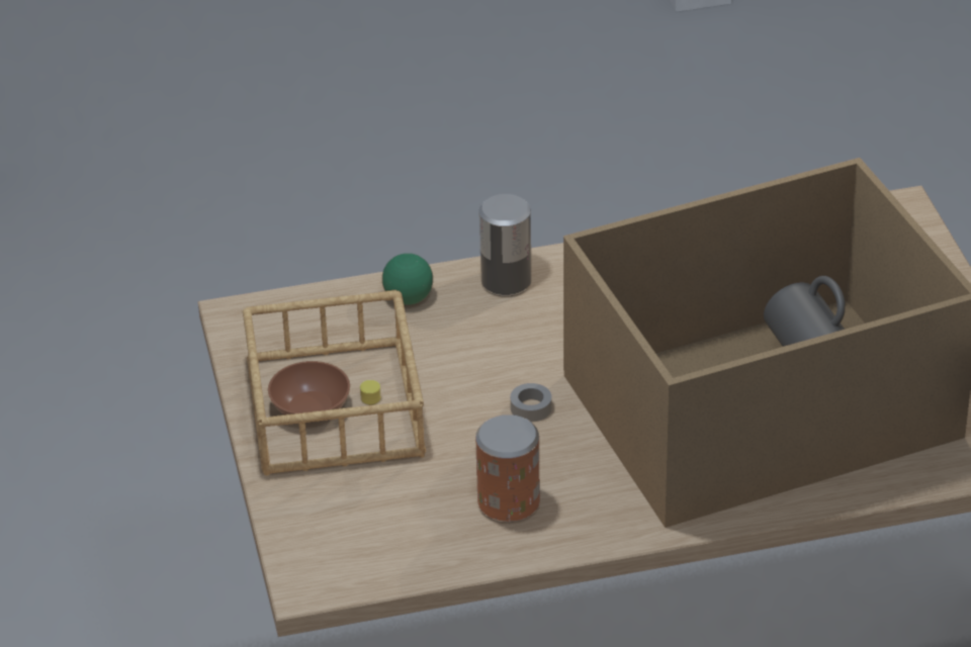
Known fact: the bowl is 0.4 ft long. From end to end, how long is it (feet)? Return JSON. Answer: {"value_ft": 0.4}
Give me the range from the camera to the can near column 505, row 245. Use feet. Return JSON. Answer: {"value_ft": 14}
